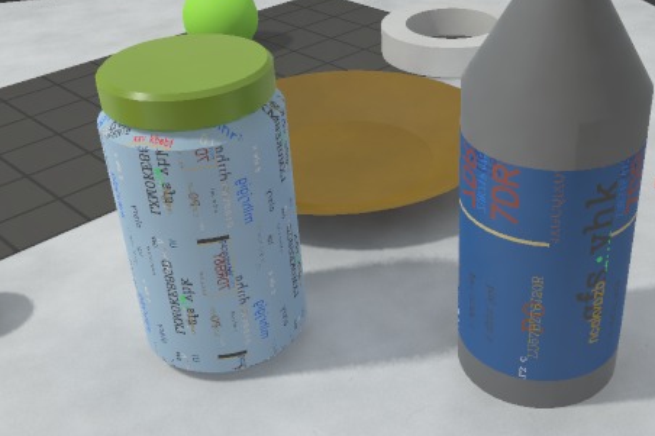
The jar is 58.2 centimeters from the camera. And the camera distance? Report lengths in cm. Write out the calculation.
Distance: about 58.2 cm (from the question)
Answer: 58.2 cm
